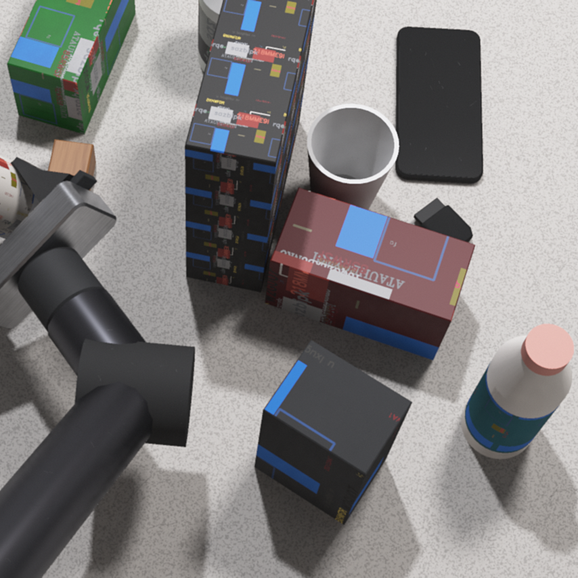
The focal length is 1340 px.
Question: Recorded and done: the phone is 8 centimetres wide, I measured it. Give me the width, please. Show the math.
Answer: Physical span ≈ 8.0 cm, as given
Answer: 8.0 cm
